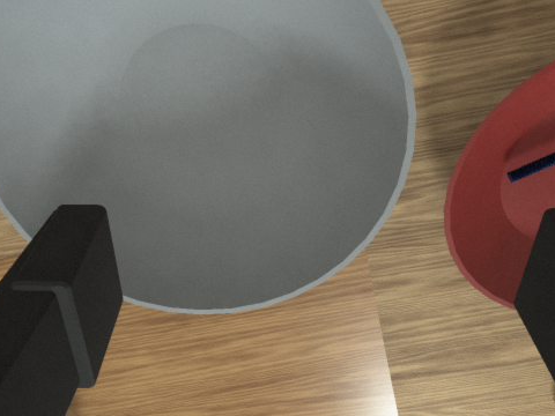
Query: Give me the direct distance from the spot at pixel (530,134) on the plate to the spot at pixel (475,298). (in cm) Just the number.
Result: 10.6
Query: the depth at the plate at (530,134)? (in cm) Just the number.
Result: 26.3
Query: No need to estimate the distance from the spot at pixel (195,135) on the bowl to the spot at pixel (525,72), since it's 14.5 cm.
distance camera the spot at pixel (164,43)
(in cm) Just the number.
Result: 22.2
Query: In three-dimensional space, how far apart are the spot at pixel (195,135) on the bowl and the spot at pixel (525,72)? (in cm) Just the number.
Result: 14.5
